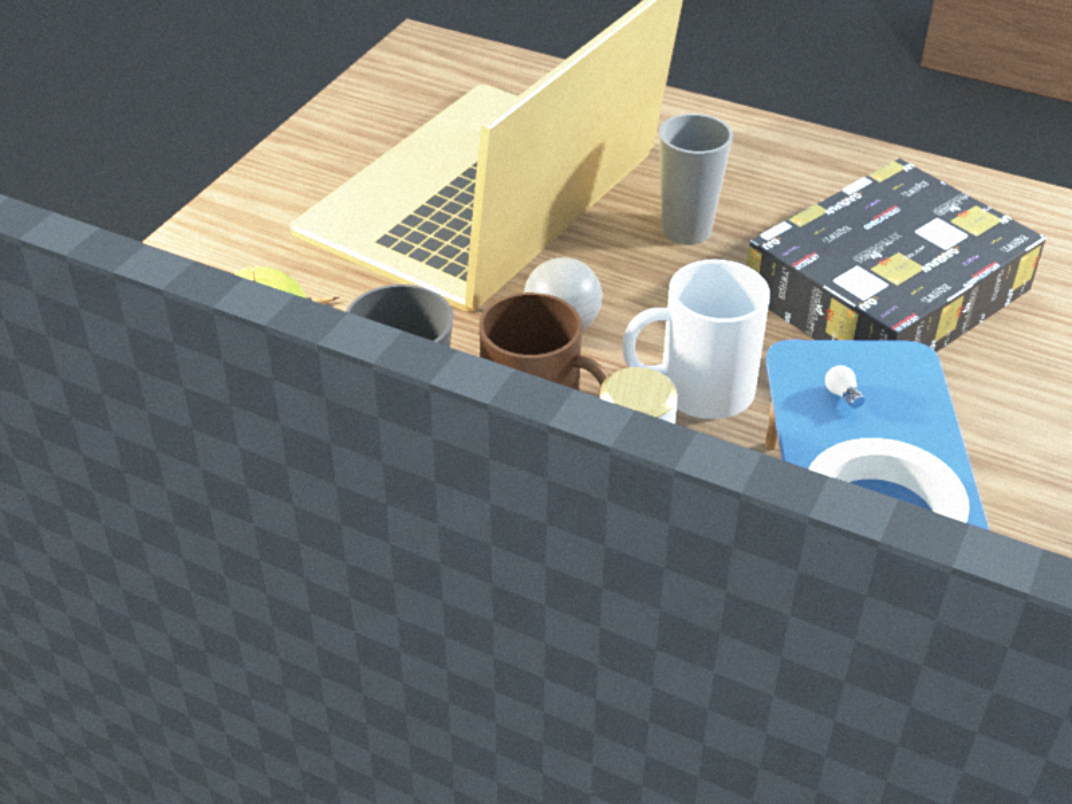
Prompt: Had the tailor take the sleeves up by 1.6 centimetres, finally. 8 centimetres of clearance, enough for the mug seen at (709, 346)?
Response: No.

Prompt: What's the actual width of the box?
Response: 21.6 centimetres.

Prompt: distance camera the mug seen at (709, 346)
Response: 111.4 centimetres.

